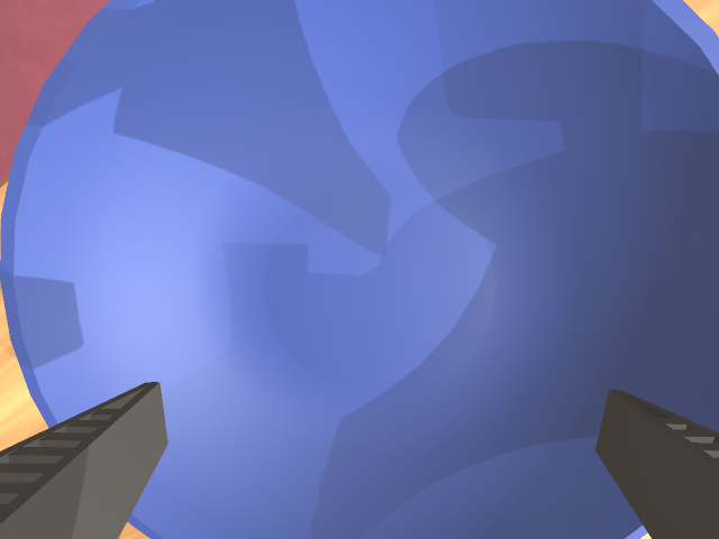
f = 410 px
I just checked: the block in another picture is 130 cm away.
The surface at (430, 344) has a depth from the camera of 13.2 cm.
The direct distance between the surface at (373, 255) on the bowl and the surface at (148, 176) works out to 6.3 cm.
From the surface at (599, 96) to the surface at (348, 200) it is 6.5 cm.
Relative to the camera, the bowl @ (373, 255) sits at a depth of 12.4 cm.
